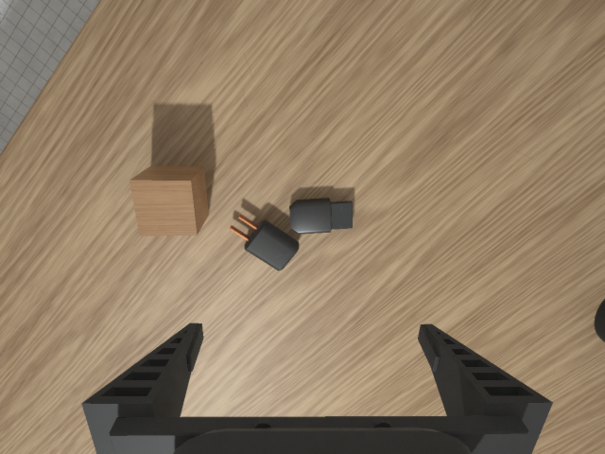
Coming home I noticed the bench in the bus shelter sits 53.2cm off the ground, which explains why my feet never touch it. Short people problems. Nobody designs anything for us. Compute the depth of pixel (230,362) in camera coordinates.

approx. 36.7cm

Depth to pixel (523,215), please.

approx. 31.3cm

